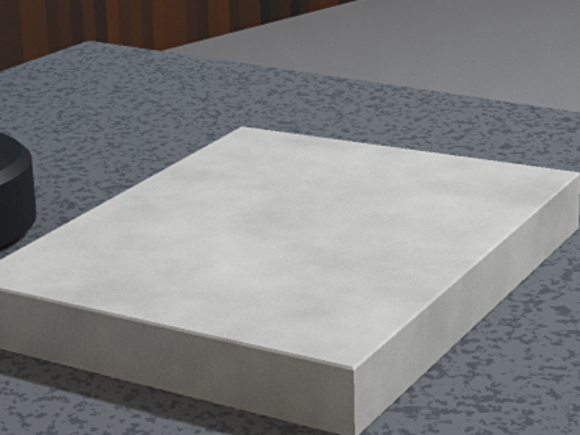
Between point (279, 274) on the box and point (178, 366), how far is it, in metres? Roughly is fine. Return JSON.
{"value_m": 0.06}
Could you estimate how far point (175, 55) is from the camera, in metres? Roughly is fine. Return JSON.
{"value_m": 0.97}
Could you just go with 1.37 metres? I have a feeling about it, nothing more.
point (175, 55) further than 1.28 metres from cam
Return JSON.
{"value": false}
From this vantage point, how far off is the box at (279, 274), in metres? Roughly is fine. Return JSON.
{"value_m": 0.58}
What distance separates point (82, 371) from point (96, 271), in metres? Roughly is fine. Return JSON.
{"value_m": 0.04}
